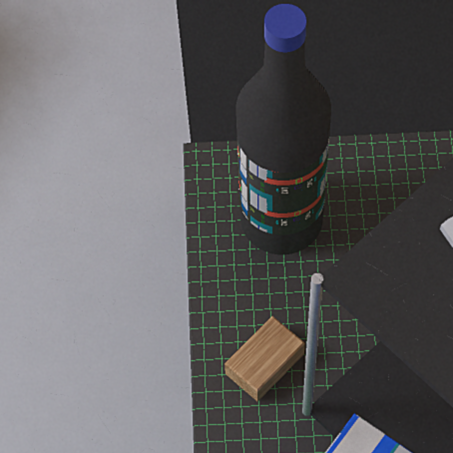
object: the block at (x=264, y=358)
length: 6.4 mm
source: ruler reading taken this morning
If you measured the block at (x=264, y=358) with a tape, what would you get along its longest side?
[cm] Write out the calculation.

6.4 mm can't be right, so I'll go by the picture.
Depth ≈ 114.0 cm
Edge pixels: (238, 384), (290, 332)
Size in pixels = sqrt((290 - 238)^2 + (384 - 332)^2) = 74 px
Focal length ≈ 1320 px
Actual size = depth * size in pixels / focal length = 114.0 * 74 / 1320 = 6.4 cm
